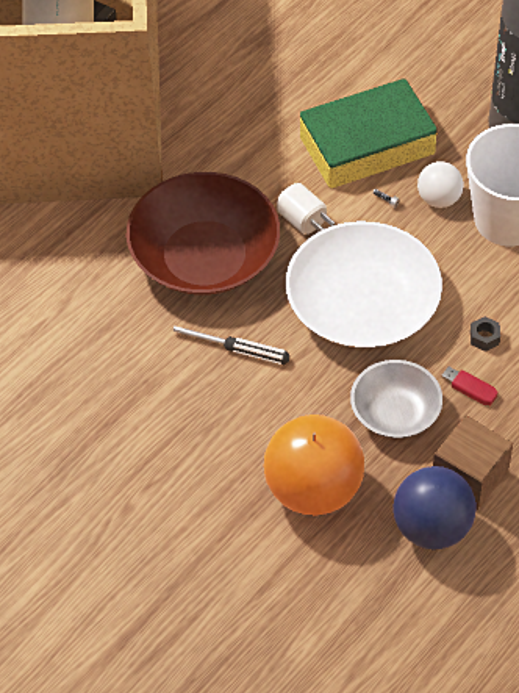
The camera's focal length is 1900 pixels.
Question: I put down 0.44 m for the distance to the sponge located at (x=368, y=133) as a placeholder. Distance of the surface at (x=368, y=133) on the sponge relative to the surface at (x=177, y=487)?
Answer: ~0.4 m

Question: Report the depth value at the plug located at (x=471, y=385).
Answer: ~1.65 m

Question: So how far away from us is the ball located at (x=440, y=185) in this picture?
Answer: ~1.74 m

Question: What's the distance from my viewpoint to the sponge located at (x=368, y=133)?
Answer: ~1.78 m

